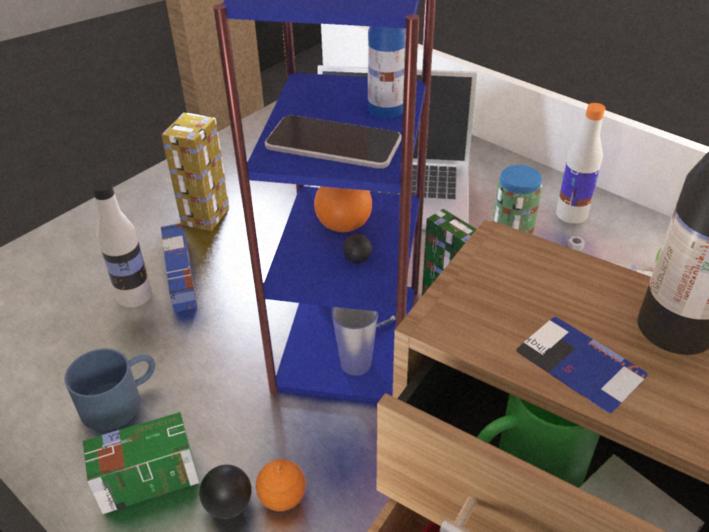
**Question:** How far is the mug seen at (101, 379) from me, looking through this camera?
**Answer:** 110.6 centimeters

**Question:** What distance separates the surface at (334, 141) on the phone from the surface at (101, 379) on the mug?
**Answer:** 53.4 centimeters

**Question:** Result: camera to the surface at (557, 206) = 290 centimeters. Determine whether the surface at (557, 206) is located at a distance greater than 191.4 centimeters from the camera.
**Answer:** yes

